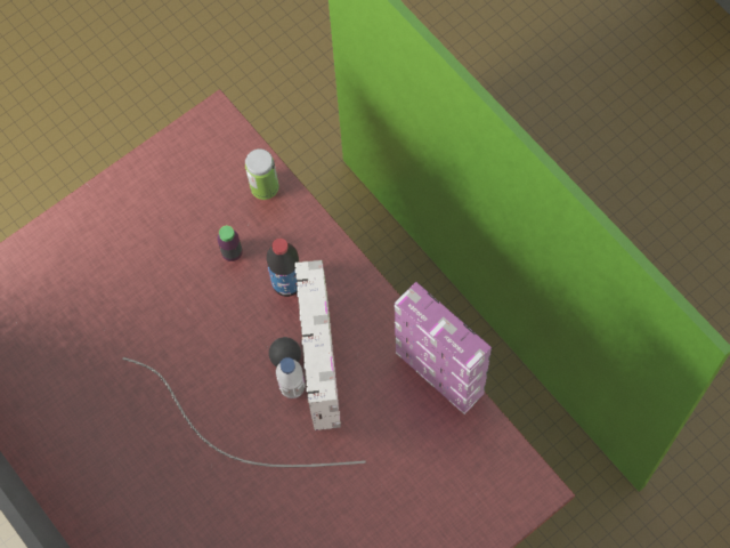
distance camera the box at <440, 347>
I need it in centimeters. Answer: Its depth is about 272 cm.
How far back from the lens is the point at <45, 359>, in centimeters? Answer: The point at <45, 359> sits about 302 cm away.
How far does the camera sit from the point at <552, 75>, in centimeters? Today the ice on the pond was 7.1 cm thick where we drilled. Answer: Around 413 cm.
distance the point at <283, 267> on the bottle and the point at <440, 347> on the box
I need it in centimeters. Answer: Approximately 39 cm.
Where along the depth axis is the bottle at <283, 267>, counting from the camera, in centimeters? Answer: About 292 cm.
